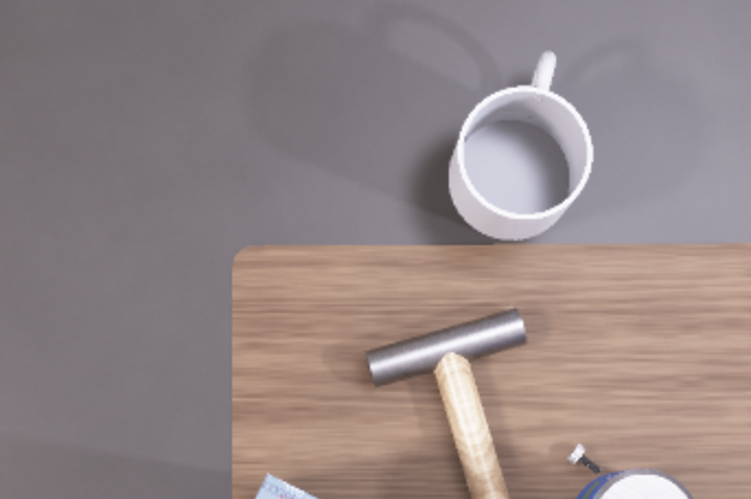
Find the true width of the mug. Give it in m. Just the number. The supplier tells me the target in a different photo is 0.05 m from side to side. 0.11
